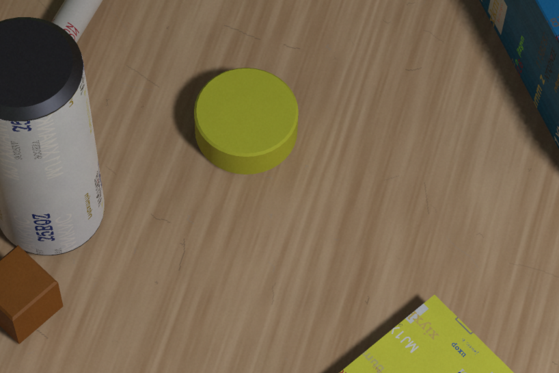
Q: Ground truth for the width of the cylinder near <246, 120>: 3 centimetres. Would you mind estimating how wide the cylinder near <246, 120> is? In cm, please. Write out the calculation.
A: True size ≈ 3.0 cm (your figure)
No estimate is needed, so the answer is 3.0 cm.
